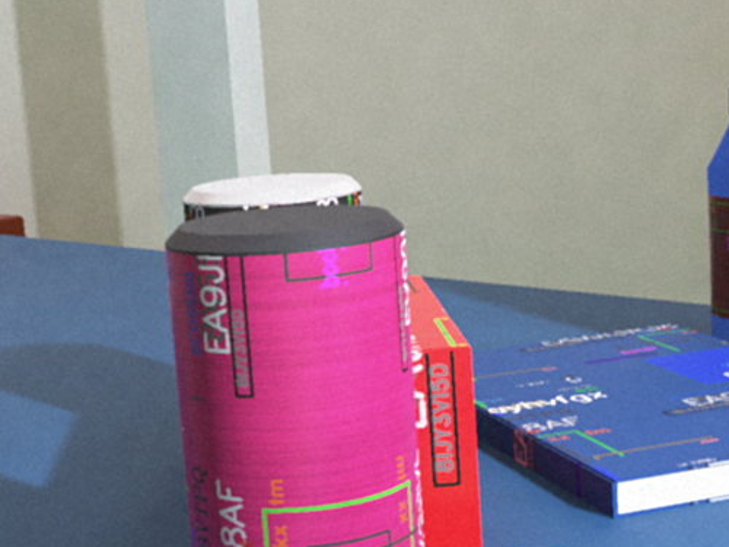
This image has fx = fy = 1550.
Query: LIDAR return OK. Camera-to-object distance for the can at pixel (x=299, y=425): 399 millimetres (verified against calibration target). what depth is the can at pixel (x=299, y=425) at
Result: It's 399 millimetres away.
